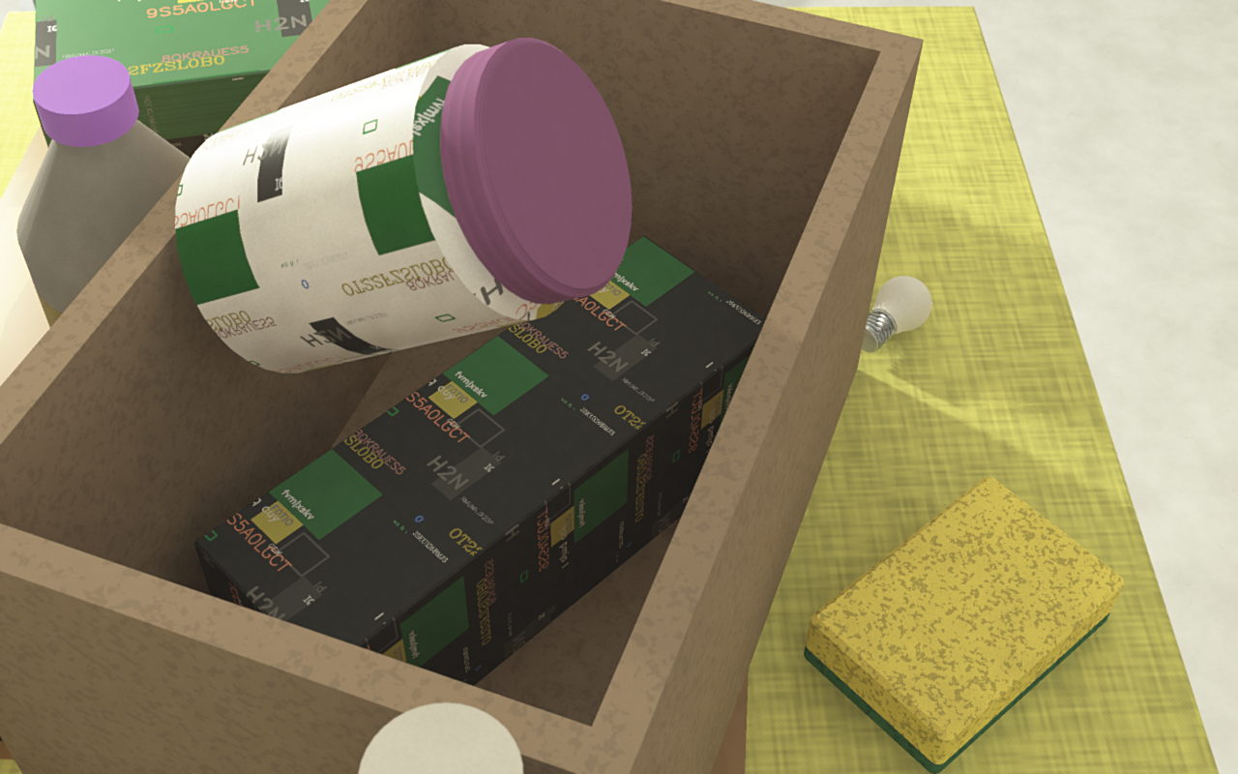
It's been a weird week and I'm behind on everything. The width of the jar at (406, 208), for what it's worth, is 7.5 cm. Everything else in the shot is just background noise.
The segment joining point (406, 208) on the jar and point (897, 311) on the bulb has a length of 30.5 cm.
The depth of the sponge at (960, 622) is 54 cm.
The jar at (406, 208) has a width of 7.5 cm.
